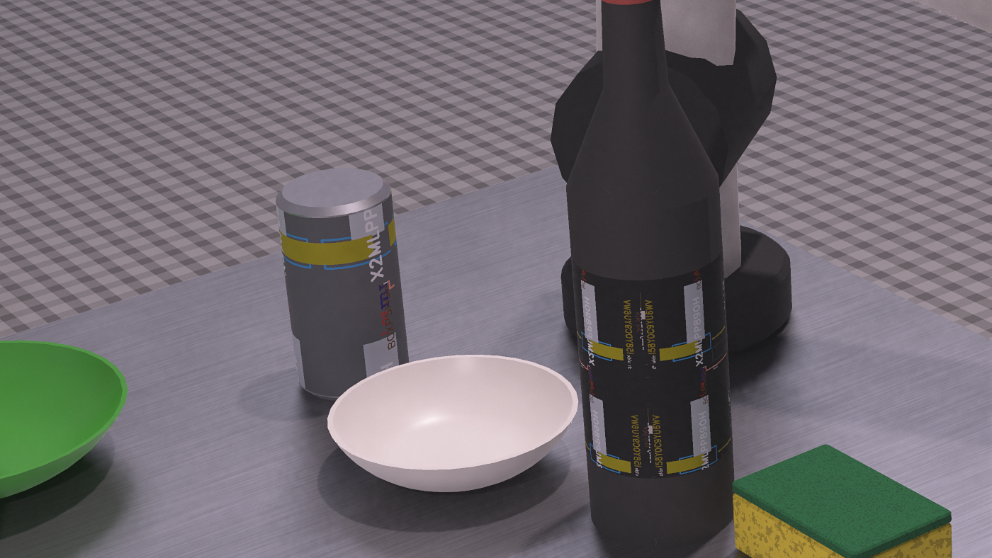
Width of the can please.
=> It's about 6 centimeters across.
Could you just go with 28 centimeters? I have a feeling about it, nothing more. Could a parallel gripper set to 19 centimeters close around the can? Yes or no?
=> yes
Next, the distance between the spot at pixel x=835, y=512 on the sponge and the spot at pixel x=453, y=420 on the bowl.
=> Close to 28 centimeters.
